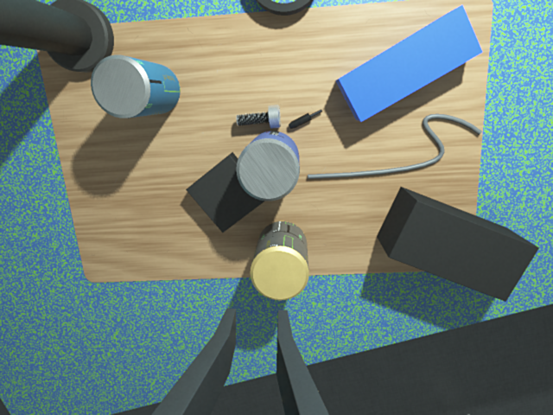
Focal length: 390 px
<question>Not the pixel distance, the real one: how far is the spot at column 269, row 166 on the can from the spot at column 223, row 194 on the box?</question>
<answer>0.12 metres.</answer>
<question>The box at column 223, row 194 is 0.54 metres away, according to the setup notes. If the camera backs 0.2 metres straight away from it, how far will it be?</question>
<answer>0.74 metres.</answer>
